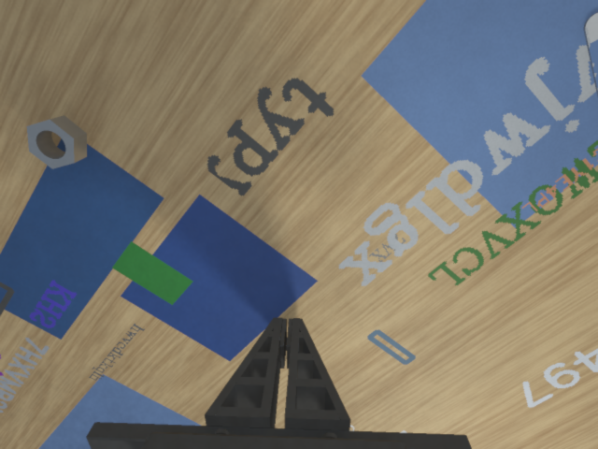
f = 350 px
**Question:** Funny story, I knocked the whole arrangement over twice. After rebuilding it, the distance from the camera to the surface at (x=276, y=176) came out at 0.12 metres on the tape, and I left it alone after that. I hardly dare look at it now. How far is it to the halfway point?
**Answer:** 0.06 metres

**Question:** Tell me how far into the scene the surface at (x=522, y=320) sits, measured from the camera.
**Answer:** 0.145 metres

